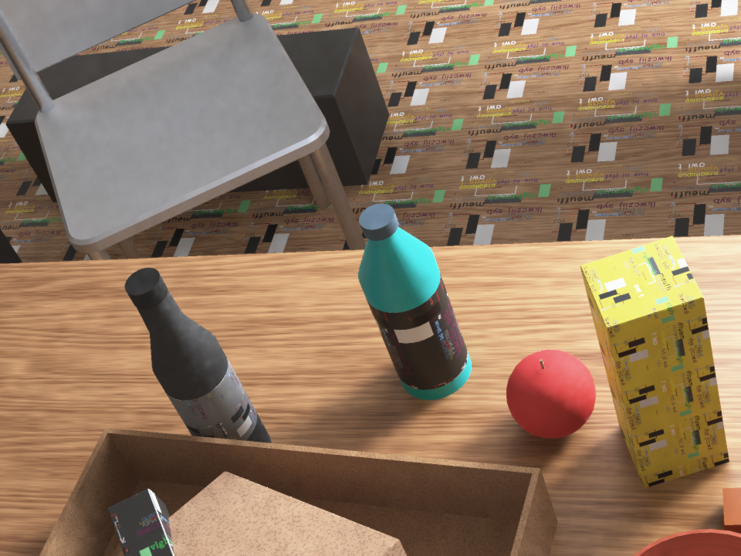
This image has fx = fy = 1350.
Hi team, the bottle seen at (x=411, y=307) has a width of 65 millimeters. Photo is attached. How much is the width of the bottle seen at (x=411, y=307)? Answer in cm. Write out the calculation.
True size ≈ 6.5 cm (given)
So the width is 6.5 cm.
